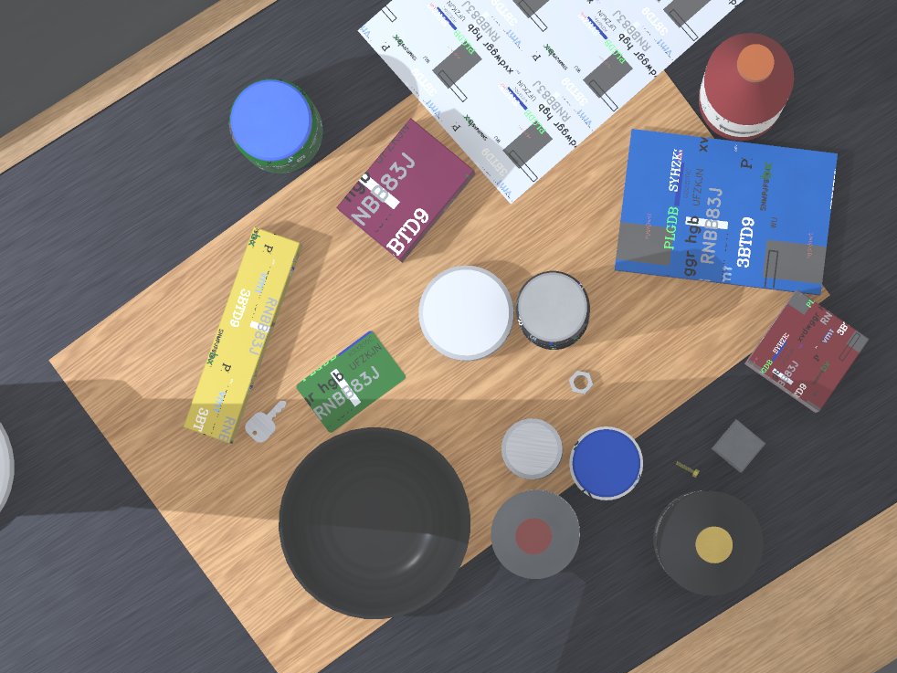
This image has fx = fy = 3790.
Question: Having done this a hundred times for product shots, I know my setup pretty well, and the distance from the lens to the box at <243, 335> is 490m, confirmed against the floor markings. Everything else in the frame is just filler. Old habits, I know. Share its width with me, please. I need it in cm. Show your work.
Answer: 490m can't be right, so I'll go by the picture.
Distance from the camera ≈ 338.7 cm
Endpoints: (218, 326), (267, 344)
Span in the image = √((267 − 218)² + (344 − 326)²) = 52 px
Actual span = distance from the camera × span in the image ÷ focal length = 338.7 × 52 ÷ 3790 = 4.6 cm
